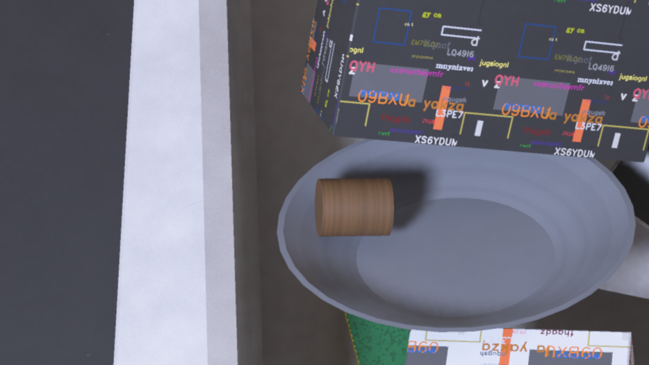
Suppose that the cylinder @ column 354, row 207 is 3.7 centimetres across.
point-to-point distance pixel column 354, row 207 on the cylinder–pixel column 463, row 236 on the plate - 6.1 centimetres.
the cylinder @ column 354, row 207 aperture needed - 3.7 centimetres.
